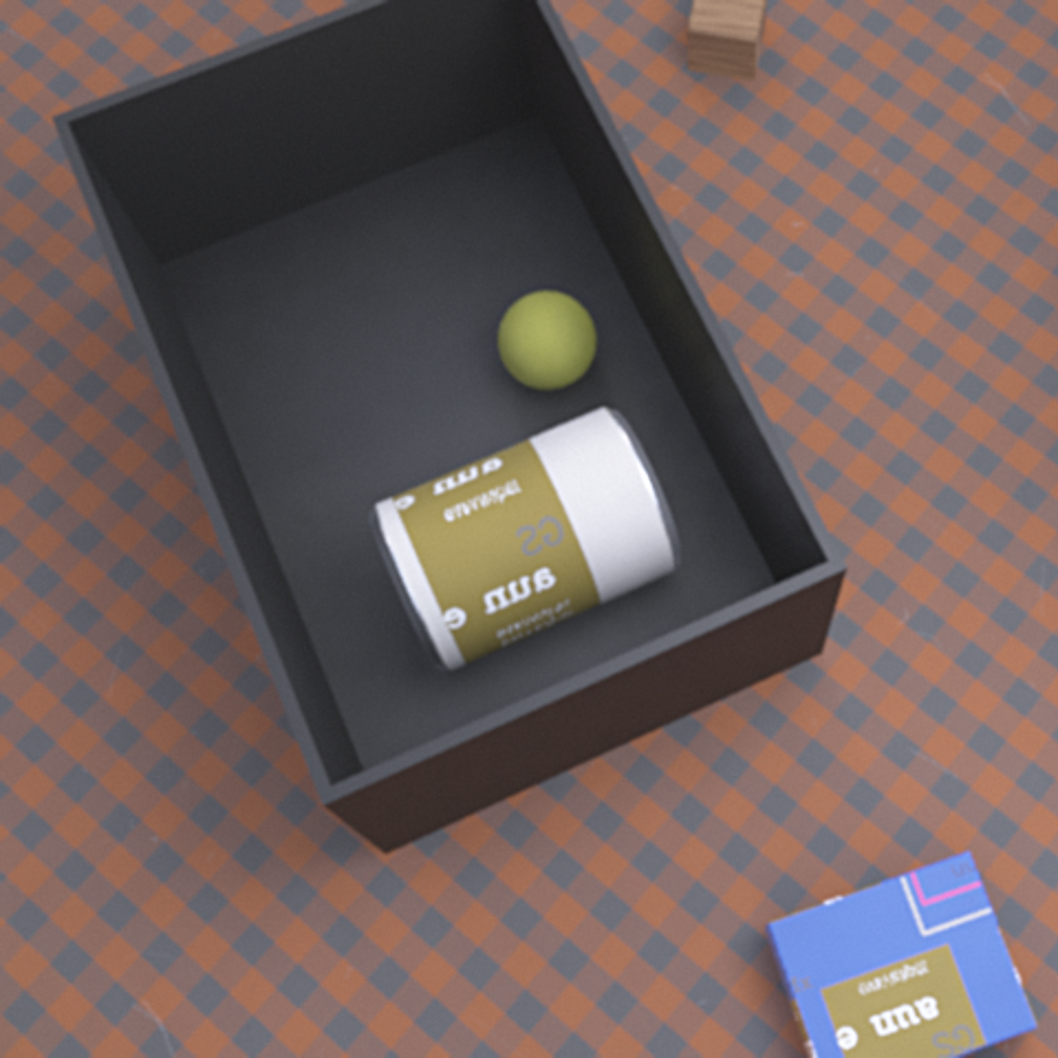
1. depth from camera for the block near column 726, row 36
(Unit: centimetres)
75.8 cm
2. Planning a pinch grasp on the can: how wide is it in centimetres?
7.1 cm
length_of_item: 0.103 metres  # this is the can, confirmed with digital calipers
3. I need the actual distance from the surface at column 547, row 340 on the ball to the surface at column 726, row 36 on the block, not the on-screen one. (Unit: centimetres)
17.1 cm
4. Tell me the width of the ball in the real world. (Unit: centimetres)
3.9 cm
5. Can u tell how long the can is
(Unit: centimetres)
10.3 cm
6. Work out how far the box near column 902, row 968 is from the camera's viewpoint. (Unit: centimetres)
59.3 cm
